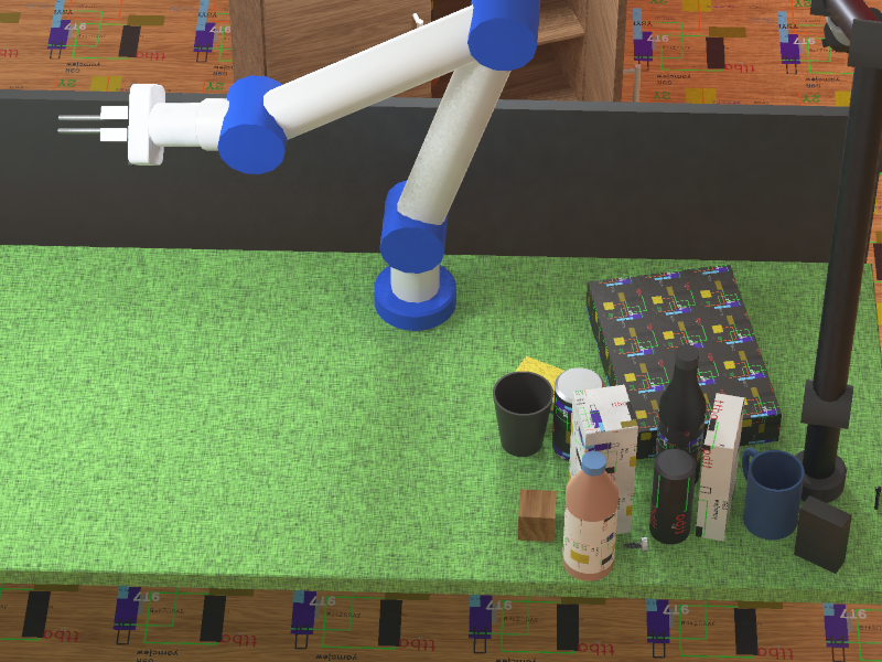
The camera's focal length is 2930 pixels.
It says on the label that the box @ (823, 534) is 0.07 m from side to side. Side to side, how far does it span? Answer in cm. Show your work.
True span ≈ 7.0 cm, as given
Answer: 7.0 cm
